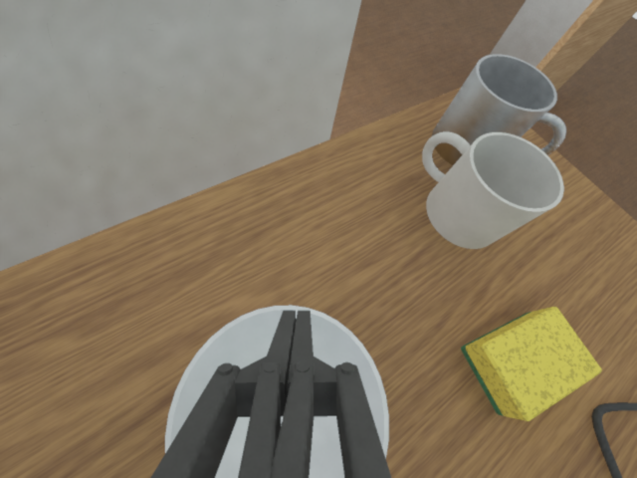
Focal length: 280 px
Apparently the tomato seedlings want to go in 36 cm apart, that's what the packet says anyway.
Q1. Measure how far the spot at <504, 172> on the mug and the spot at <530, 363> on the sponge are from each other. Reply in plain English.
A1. I get 18.5 cm.

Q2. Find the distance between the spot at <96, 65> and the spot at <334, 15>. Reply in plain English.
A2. Approximately 42.5 cm.

